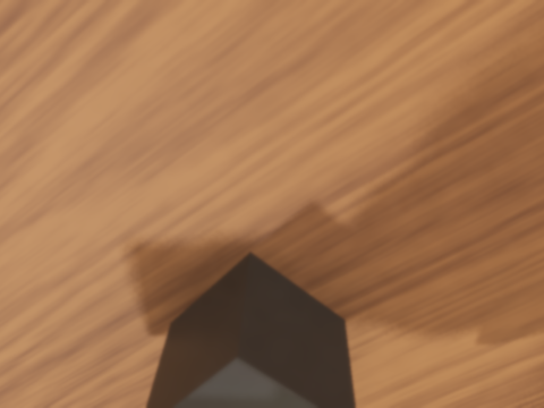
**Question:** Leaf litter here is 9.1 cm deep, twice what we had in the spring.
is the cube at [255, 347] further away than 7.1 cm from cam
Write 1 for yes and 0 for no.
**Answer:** 1

